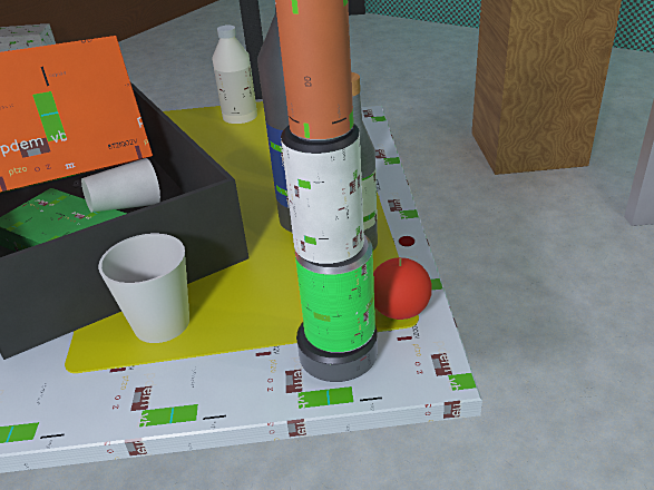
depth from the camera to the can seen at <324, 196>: 53.8 centimeters
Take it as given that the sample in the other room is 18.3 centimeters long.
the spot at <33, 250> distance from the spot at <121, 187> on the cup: 20.4 centimeters
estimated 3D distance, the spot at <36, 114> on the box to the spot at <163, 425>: 43.6 centimeters
